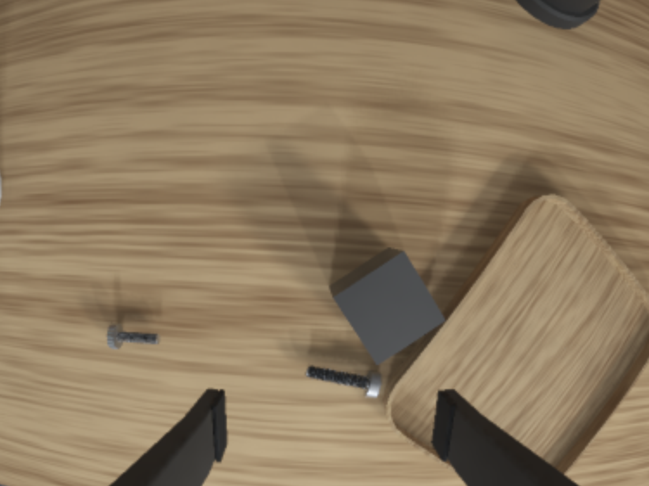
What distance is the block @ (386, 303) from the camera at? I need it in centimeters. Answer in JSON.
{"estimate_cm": 24}

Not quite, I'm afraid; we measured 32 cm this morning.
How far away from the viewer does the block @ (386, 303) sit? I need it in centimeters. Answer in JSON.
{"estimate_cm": 32}

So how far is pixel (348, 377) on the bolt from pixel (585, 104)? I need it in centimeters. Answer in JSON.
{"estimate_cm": 38.3}

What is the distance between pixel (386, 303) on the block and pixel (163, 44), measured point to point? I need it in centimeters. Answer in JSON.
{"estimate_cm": 32.5}

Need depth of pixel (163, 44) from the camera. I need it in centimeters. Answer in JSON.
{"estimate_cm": 37}

